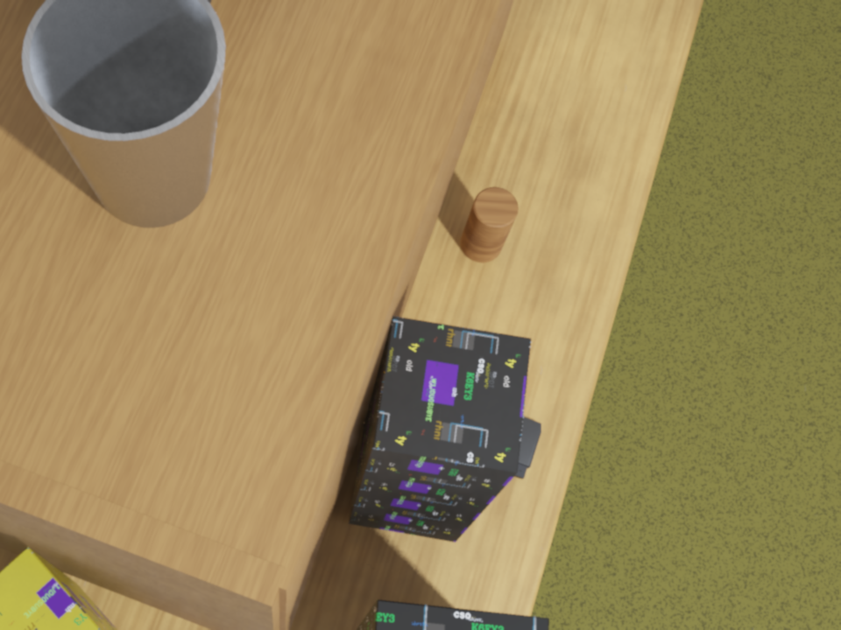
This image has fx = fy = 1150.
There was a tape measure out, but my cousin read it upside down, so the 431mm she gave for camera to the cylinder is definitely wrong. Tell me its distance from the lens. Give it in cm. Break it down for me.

Actual size ≈ 3.0 cm
Edges: (469, 216), (508, 233)
Size in the image = √((508 − 469)² + (233 − 216)²) = 43 px
Distance = focal length × actual size ÷ size in the image = 1150 × 3.0 ÷ 43 = 80.2 cm
